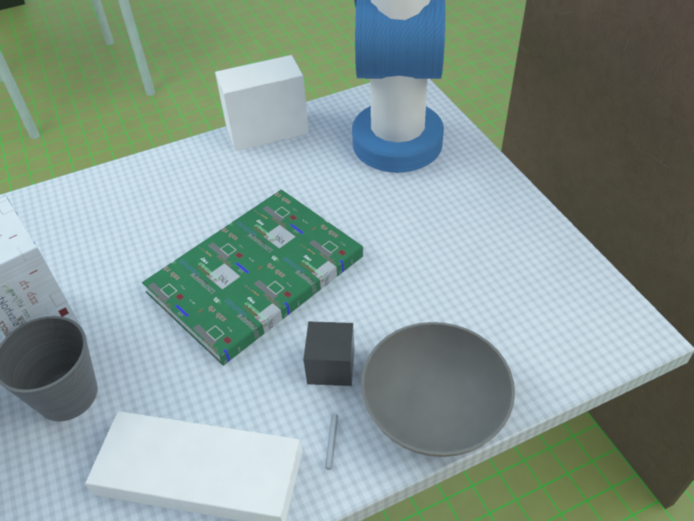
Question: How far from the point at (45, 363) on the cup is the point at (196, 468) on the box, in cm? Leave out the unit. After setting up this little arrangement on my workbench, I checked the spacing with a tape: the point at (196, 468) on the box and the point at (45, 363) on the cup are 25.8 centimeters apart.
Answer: 25.8

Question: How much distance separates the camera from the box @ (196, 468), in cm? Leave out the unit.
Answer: 76.2

